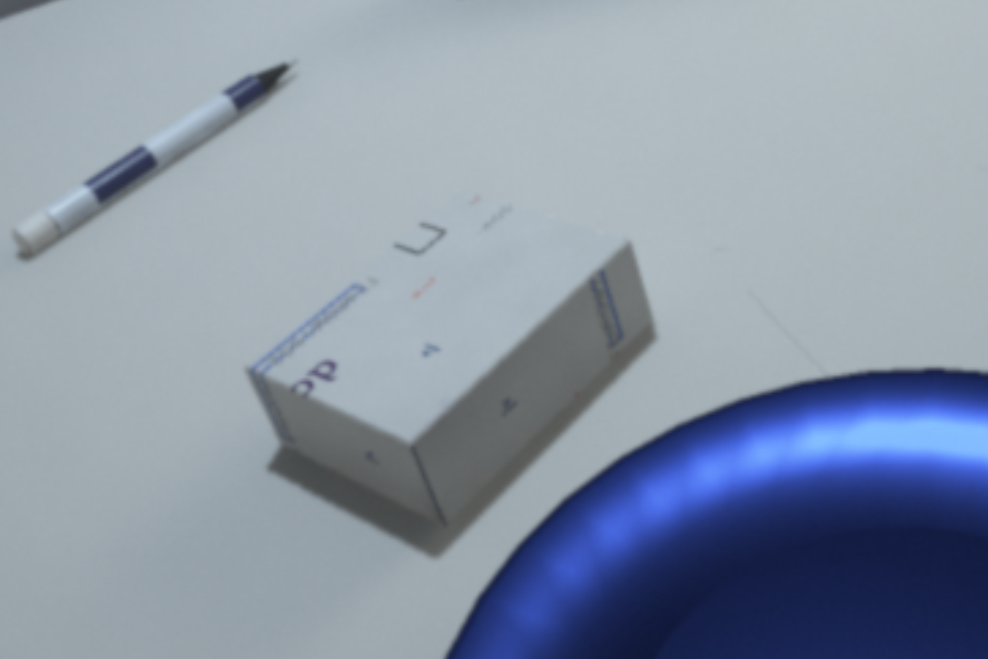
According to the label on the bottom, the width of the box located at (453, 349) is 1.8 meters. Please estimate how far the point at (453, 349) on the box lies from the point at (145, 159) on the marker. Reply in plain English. Around 0.257 meters.
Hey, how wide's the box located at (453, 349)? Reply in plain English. Roughly 0.104 meters. The 1.8 meters figure must have the wrong number or unit.
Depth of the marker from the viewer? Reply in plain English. Close to 0.641 meters.
